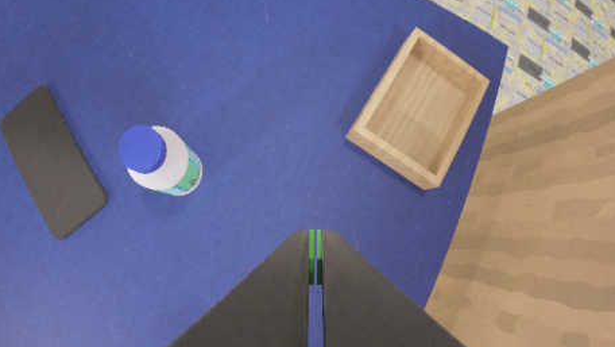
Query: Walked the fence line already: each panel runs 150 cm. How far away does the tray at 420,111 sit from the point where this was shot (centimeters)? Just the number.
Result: 38.4
